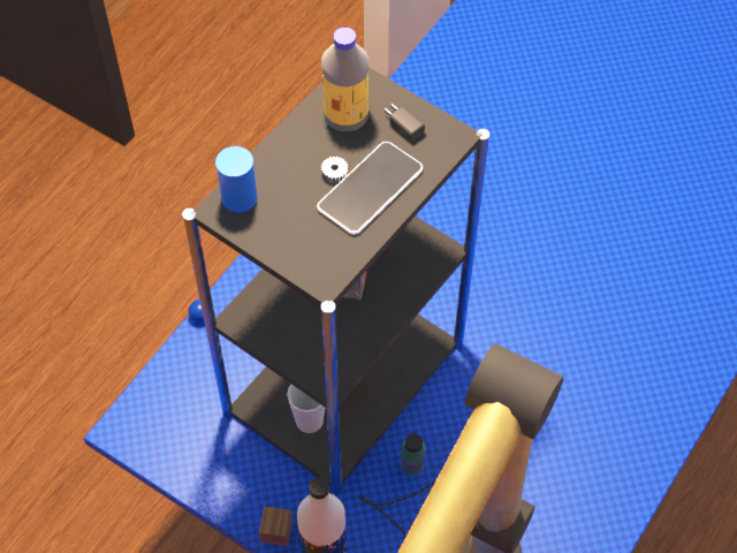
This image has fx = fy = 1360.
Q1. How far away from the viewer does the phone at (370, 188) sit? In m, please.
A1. 1.92

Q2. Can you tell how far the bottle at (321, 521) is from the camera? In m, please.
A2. 2.11

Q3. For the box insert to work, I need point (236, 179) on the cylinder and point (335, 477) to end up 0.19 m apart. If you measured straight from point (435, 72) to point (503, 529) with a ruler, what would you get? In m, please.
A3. 1.13

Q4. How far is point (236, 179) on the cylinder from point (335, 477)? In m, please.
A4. 0.67

